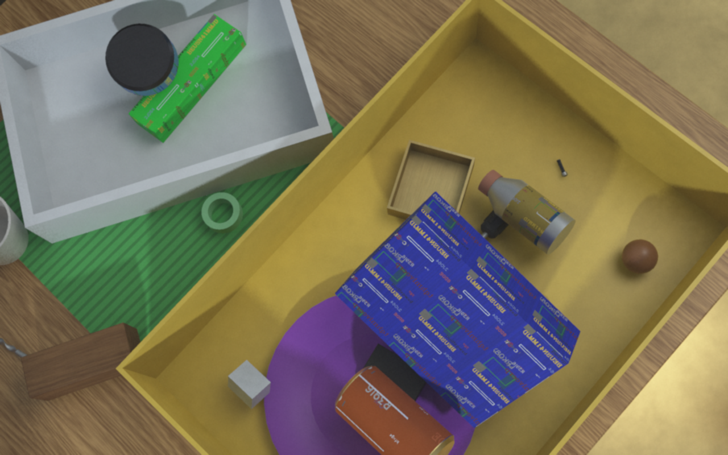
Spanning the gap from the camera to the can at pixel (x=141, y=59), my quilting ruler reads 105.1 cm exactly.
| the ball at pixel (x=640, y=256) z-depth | 98.2 cm |
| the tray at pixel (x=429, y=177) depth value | 106.4 cm |
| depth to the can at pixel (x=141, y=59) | 105.1 cm |
